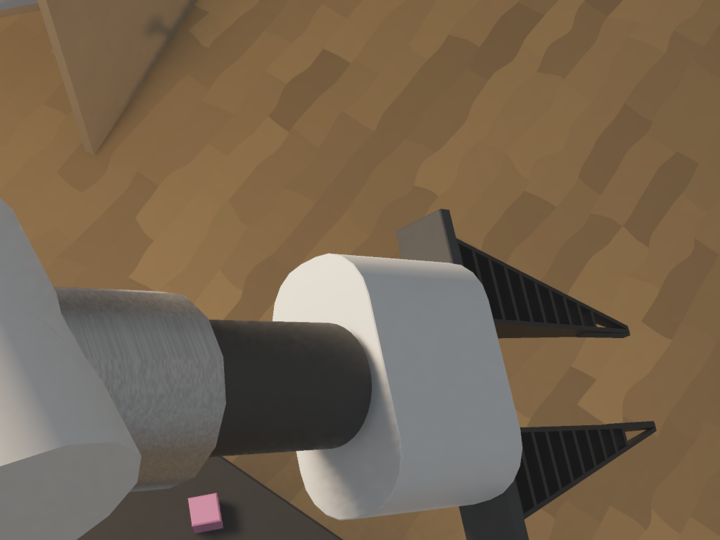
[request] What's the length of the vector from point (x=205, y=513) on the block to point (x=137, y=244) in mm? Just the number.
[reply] 963
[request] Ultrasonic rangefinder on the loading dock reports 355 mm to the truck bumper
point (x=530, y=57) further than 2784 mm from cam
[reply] no
